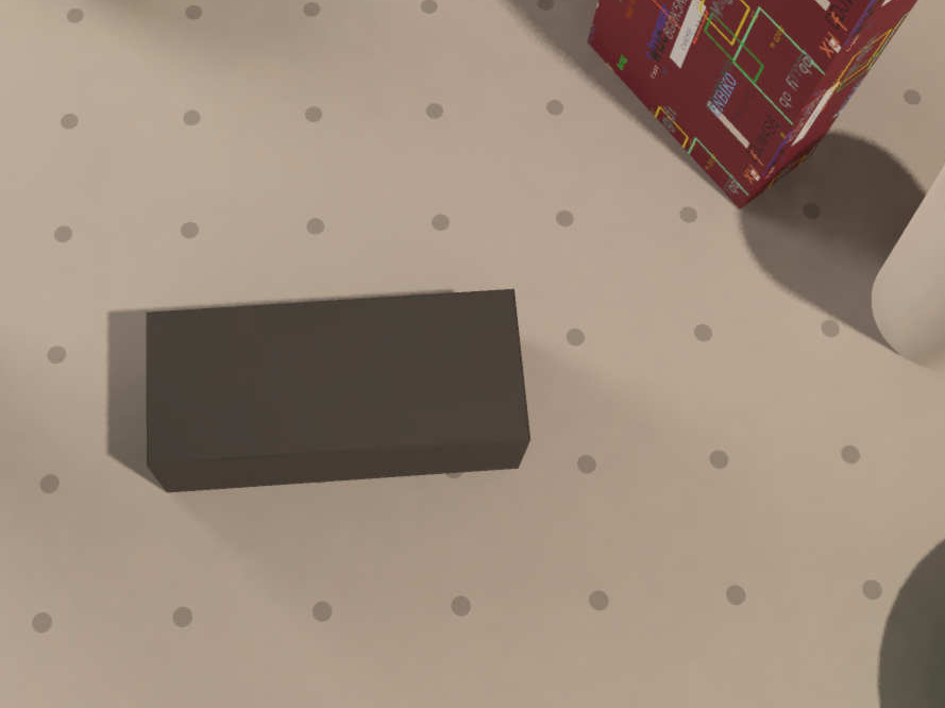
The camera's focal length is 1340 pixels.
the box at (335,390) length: 126 millimetres.
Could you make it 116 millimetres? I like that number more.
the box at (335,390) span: 126 millimetres.
